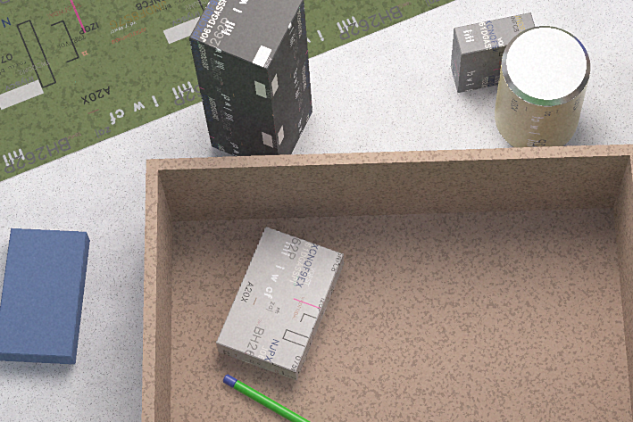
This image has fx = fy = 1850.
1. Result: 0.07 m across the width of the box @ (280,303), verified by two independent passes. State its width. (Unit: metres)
0.07
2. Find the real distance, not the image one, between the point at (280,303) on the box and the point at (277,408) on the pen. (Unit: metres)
0.08
